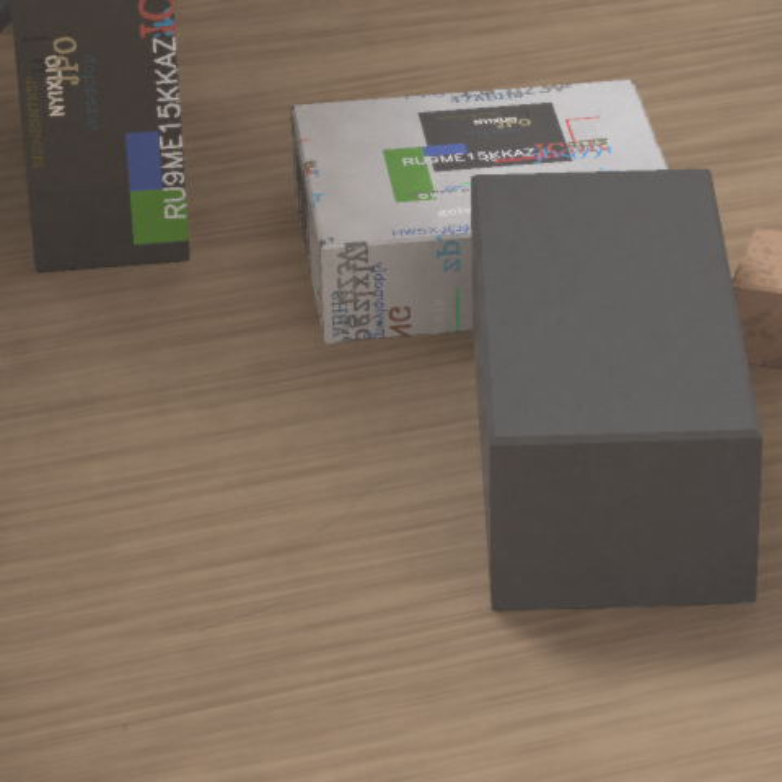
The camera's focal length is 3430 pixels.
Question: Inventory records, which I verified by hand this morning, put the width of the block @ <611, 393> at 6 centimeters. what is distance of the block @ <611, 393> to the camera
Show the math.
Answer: Real span ≈ 6.0 cm (your figure)
Edge pixels: (478, 393), (751, 384)
Span in pixels = √((751 − 478)² + (393 − 384)²) = 273 px
Distance = focal length × real span / span in pixels = 3430 × 6.0 / 273 = 75.4 cm
